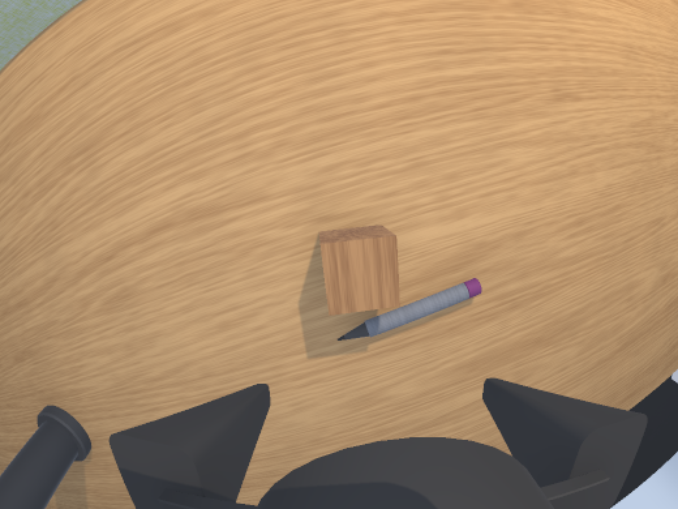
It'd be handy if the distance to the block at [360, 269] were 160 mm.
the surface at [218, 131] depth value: 242 mm.
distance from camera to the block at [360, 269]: 224 mm.
